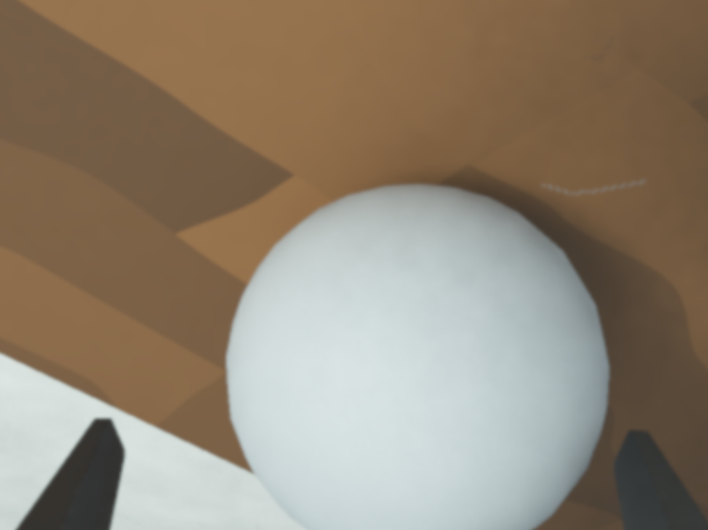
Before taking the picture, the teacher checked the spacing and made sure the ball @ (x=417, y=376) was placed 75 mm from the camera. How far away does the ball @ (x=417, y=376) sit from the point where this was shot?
75 mm.
